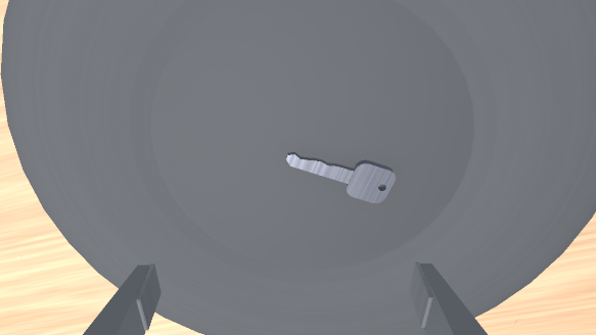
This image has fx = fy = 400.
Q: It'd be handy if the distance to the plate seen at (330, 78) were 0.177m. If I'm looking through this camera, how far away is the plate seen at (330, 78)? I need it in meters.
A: 0.175m
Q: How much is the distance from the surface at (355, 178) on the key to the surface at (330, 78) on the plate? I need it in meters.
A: 0.052m
